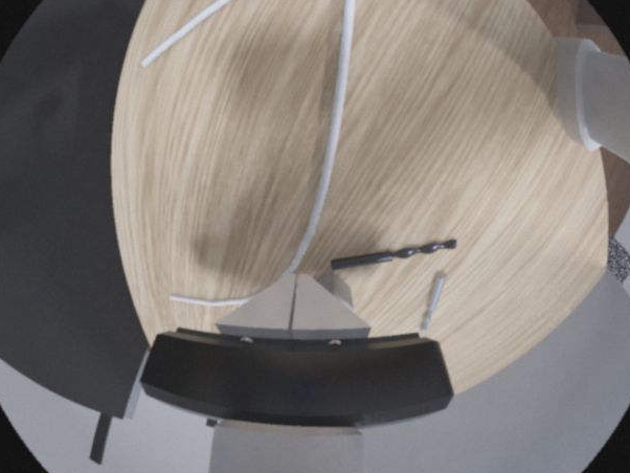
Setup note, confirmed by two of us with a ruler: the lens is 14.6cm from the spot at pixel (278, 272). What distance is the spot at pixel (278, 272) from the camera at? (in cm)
The distance between the lens and the spot at pixel (278, 272) is 14.6cm.
